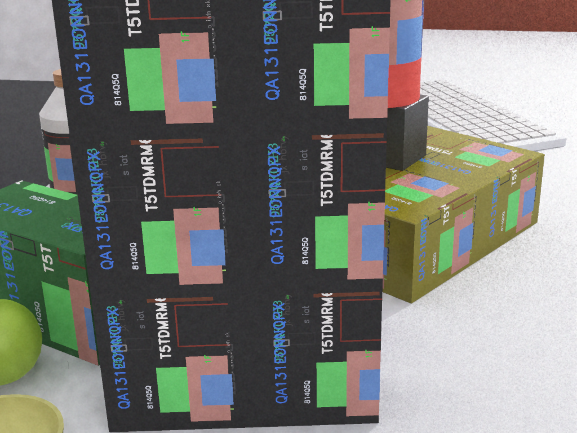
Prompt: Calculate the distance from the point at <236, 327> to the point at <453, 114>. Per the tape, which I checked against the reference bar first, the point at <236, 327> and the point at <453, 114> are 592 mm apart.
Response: 592 mm

